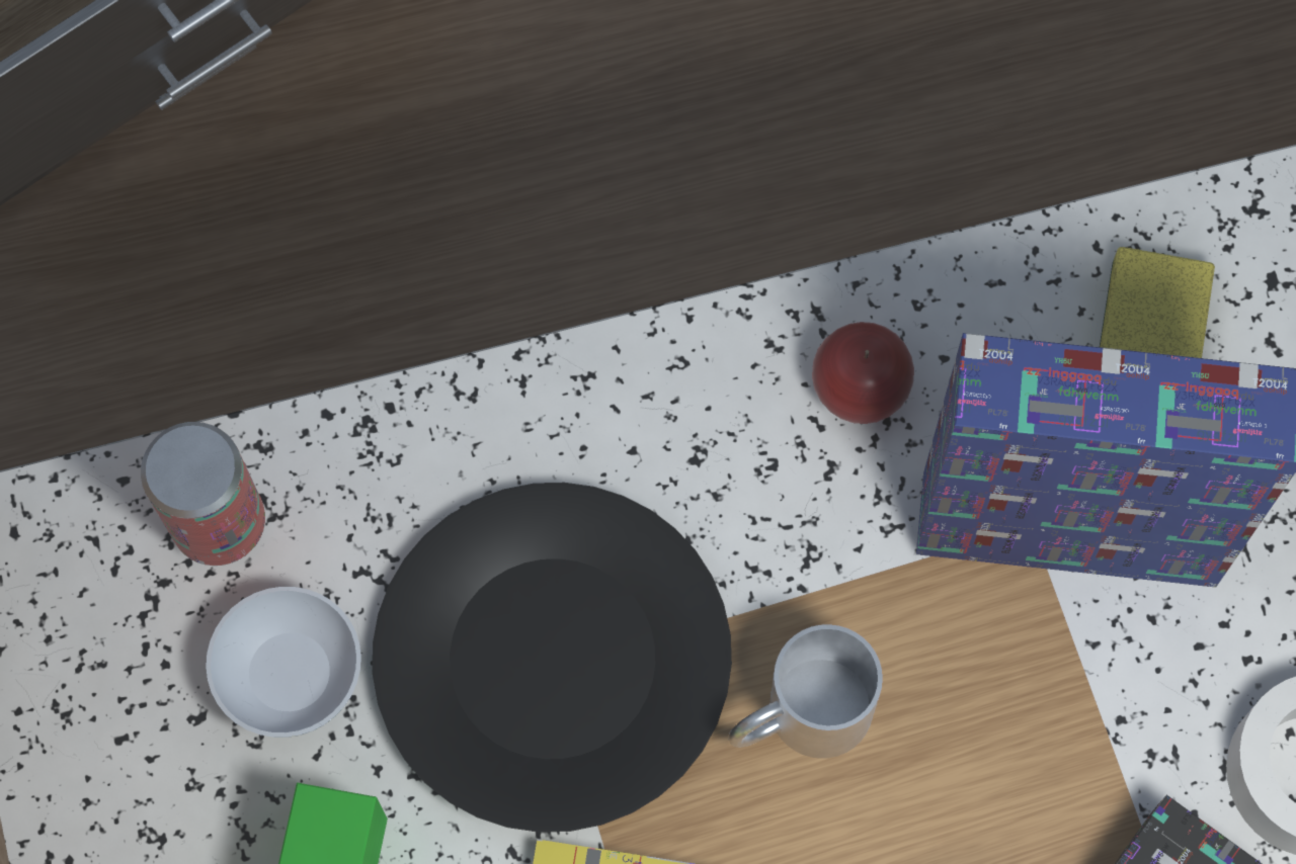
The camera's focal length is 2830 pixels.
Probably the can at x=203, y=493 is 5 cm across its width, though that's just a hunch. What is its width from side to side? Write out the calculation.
Distance ~ 183.8 cm
Edge pixels: (159, 515), (248, 471)
Size in the image = sqrt((248 - 159)**2 + (515 - 471)**2) = 99 px
True size = distance * size in the image / focal length = 183.8 * 99 / 2830 = 6.4 cm
